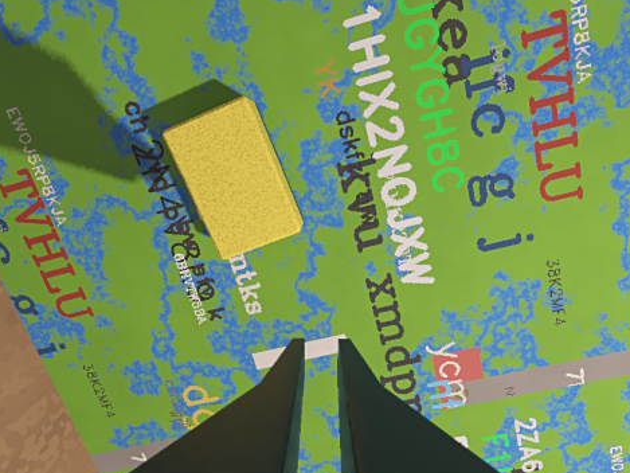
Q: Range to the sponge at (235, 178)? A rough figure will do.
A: Depth: 21 centimetres.
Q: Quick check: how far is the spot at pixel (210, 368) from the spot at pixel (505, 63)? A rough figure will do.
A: That's roughly 30 centimetres.
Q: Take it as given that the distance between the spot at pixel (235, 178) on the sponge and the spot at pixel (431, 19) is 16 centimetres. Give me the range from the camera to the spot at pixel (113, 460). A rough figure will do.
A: The depth is 32 centimetres.
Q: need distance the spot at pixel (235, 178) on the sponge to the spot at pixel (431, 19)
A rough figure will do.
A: 16 centimetres
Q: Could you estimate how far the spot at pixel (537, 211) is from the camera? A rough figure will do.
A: The camera is 25 centimetres from the spot at pixel (537, 211).
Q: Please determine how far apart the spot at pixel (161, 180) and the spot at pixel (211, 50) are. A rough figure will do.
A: 10 centimetres
